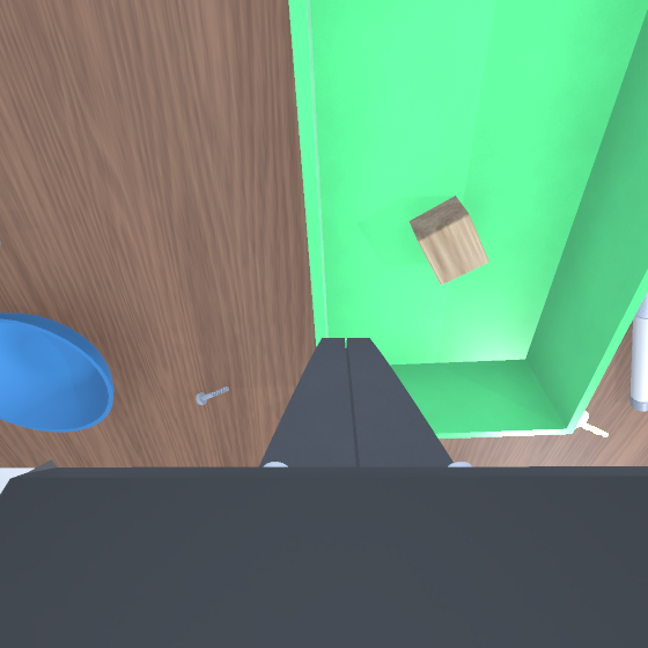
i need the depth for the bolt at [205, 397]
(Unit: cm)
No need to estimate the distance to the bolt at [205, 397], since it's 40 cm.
40 centimetres
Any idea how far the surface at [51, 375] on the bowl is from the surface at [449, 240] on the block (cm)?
37.7 centimetres
